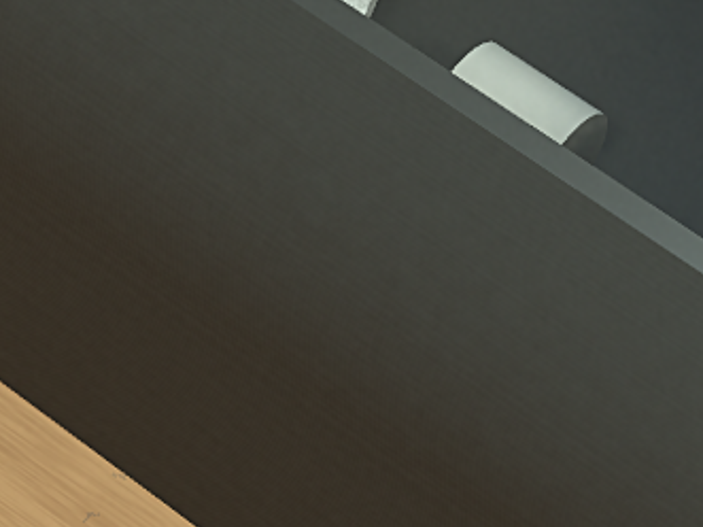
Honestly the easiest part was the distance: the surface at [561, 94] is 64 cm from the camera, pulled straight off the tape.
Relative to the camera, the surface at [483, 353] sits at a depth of 49.8 cm.
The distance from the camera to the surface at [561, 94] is 64 cm.
